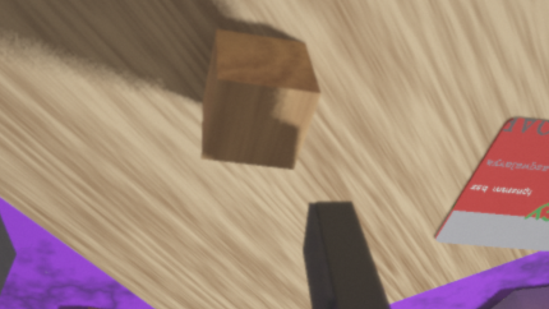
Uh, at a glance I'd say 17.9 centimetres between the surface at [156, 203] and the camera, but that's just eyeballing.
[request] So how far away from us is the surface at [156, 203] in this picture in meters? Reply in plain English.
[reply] That's 0.154 m.
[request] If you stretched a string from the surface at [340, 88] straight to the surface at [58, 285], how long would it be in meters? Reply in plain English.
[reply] Close to 0.126 m.
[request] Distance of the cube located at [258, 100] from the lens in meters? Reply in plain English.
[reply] 0.105 m.
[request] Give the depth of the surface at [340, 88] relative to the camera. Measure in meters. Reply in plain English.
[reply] Somewhere near 0.132 m.
